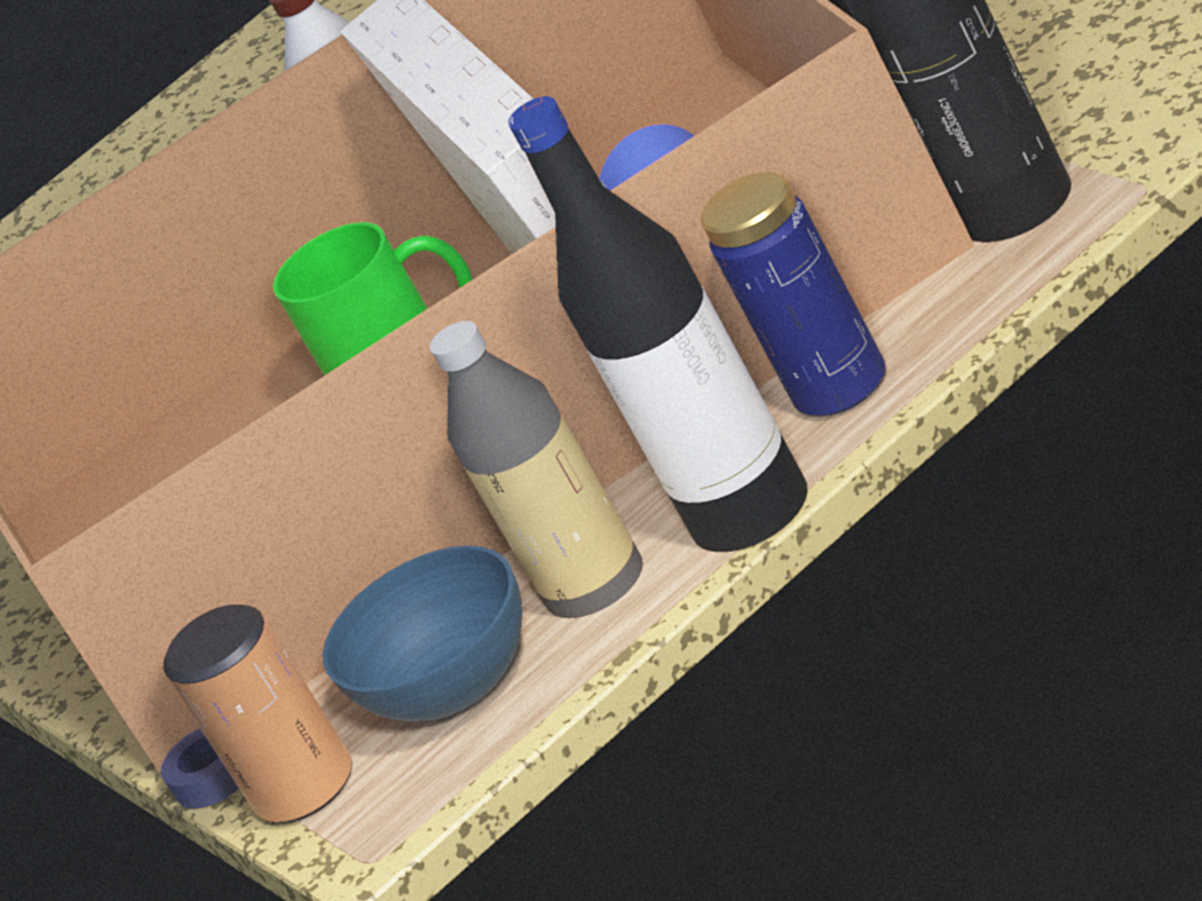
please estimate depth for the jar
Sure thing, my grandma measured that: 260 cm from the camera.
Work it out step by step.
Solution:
Distance ≈ 260.0 cm (as stated)
There's nothing to calculate: the depth is 260.0 cm.
